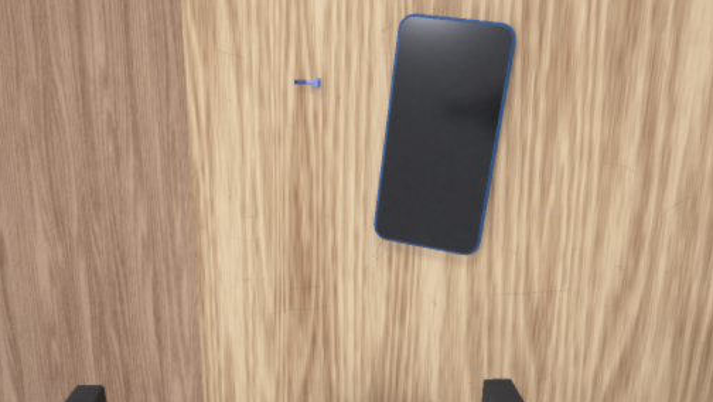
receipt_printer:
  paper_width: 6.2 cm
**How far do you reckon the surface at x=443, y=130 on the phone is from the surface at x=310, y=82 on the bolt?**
9.5 cm

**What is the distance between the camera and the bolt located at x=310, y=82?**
44.1 cm

